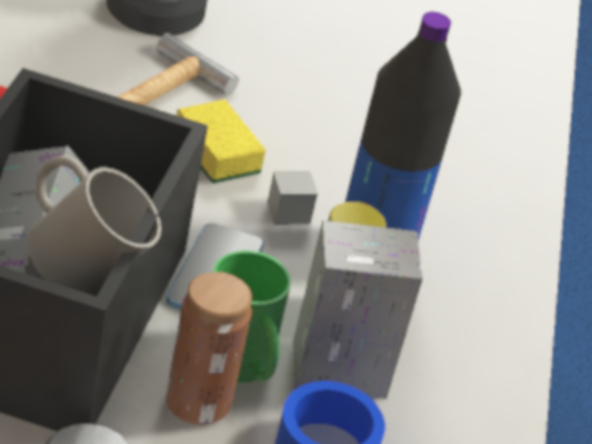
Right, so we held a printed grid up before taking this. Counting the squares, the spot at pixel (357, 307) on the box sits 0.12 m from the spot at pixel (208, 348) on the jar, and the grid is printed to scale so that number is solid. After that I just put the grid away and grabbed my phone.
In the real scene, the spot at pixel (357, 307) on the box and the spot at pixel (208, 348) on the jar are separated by 0.12 m, point to point.
